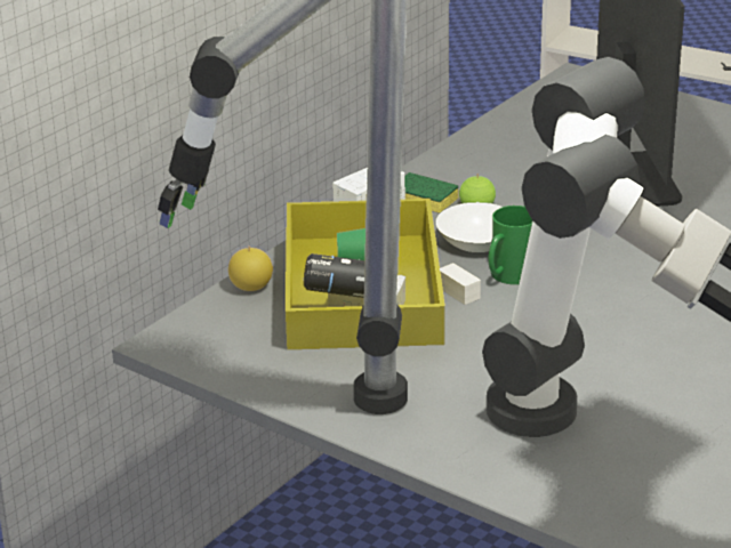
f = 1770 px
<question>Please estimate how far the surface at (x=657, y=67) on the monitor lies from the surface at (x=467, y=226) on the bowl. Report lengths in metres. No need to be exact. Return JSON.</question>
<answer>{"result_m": 0.4}</answer>
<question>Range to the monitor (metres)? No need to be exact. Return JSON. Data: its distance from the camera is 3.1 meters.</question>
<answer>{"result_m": 3.1}</answer>
